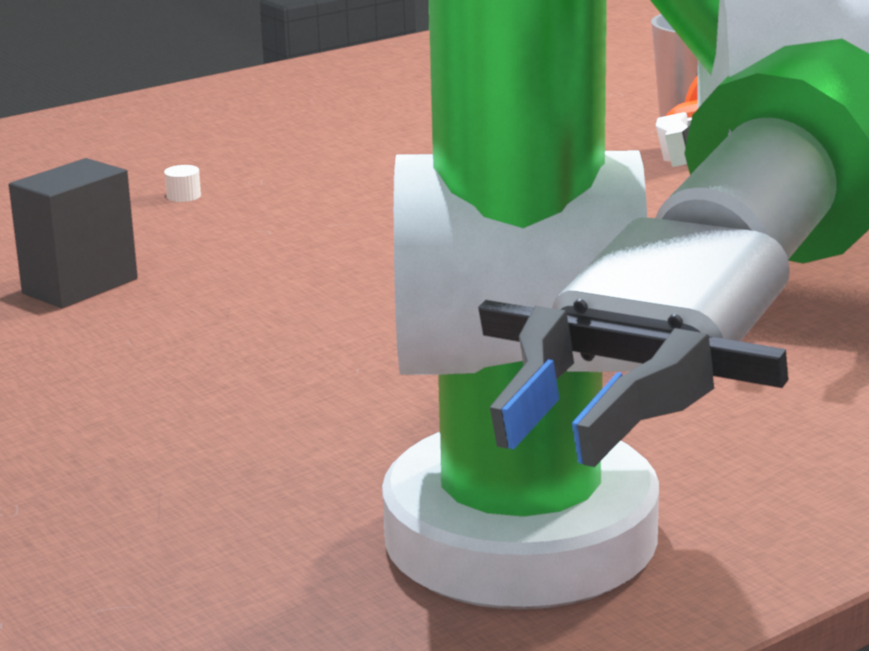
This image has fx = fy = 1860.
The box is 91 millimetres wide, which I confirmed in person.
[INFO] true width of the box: 91 millimetres
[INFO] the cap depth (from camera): 1646 millimetres
